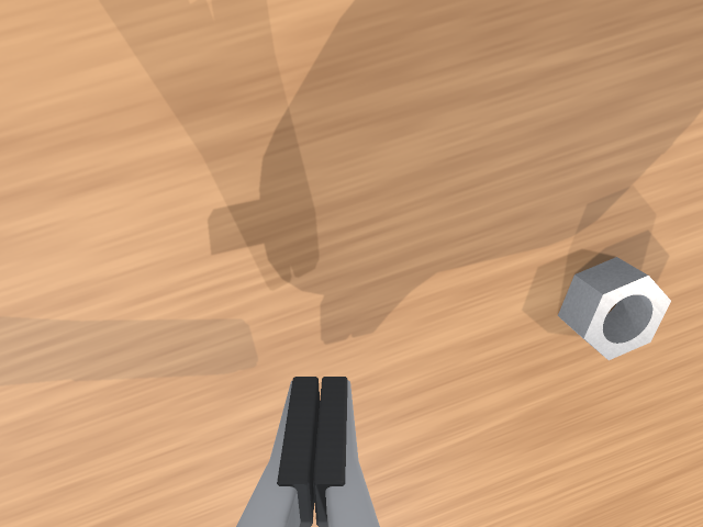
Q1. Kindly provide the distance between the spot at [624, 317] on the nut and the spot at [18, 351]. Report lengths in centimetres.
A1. 17.5

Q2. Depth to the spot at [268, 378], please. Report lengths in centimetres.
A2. 14.8

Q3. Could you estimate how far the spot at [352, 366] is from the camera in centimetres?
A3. 15.3

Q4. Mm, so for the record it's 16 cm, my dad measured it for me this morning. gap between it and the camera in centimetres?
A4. 16

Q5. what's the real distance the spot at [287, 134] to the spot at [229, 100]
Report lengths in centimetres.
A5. 1.6

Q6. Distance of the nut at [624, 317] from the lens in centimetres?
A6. 17.1

